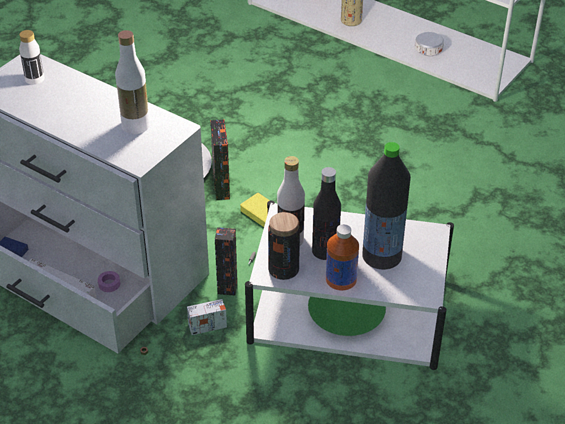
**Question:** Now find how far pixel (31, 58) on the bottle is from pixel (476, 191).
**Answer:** 1.19 m.

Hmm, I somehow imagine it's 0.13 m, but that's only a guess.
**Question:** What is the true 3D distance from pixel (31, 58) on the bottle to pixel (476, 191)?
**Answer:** 1.19 m.

